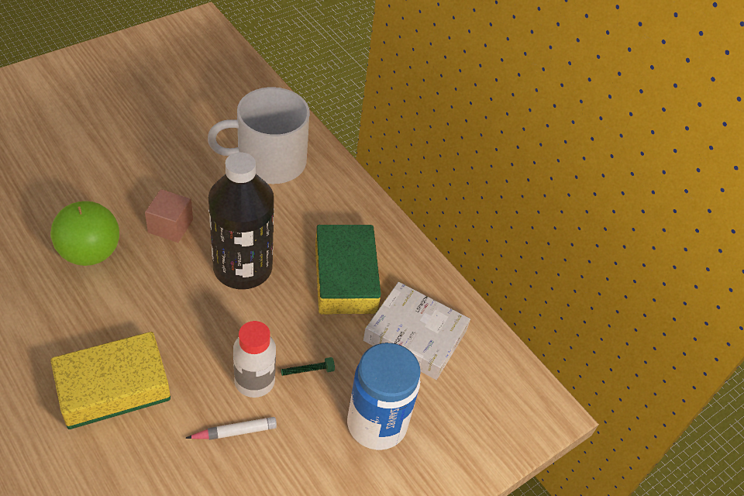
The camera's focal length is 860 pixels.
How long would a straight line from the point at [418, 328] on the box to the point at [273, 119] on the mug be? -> Somewhere around 35.1 centimetres.
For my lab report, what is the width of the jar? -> I'd estimate 5.9 centimetres.
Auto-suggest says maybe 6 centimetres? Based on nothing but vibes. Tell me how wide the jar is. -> Close to 5.9 centimetres.
